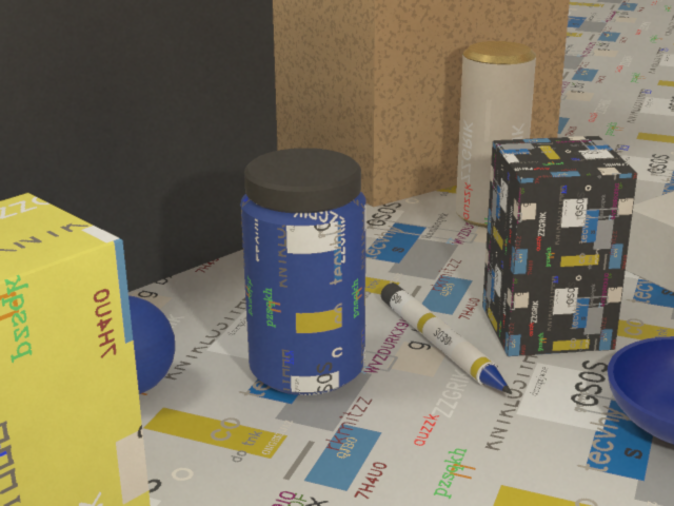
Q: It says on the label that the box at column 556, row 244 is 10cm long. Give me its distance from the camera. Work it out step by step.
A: Actual span ≈ 10.0 cm (given)
Edges: (552, 353), (565, 137)
Apparent span = √((565 - 552)² + (353 - 137)²) = 216 px
Focal length ≈ 1030 px
Depth = focal length · actual span / apparent span = 1030 · 10.0 / 216 = 47.7 cm
